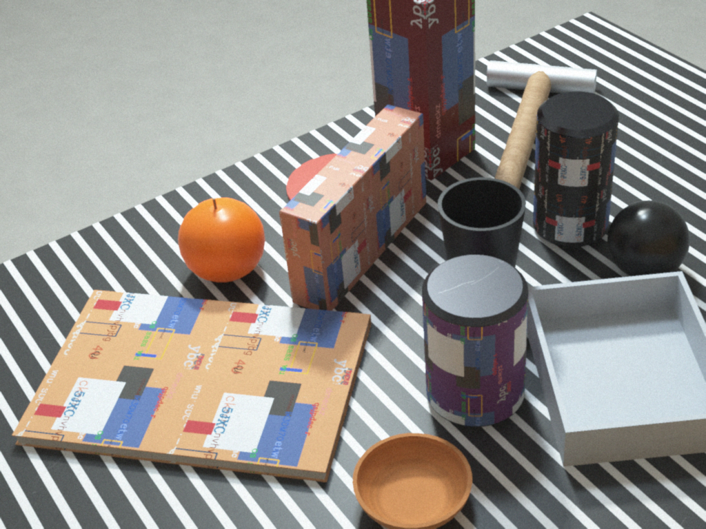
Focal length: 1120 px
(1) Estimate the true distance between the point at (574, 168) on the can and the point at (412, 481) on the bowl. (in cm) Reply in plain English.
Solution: 29.8cm or so.
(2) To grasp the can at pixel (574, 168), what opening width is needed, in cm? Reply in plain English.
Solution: 6.4cm
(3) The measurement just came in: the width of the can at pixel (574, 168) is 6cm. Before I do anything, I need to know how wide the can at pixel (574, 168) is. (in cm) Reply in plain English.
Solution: No need to estimate: it's 6cm.
